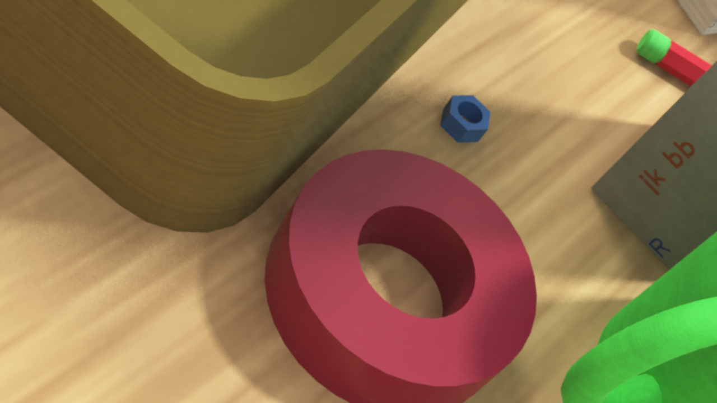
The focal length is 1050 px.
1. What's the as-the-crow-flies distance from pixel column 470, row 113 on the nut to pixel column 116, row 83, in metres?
0.125 m.
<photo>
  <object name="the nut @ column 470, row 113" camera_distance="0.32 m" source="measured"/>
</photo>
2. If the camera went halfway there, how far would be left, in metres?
0.16 m.
